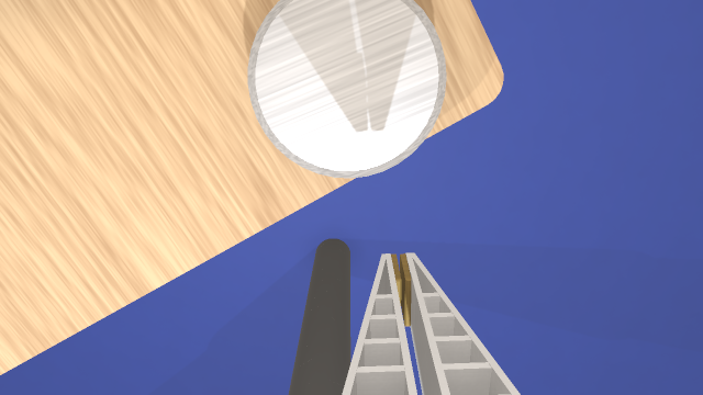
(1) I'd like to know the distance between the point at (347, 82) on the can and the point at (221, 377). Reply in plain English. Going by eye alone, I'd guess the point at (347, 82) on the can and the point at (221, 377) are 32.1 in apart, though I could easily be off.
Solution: Somewhere around 50.8 in.
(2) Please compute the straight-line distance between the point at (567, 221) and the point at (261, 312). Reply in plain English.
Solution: I get 32.3 in.
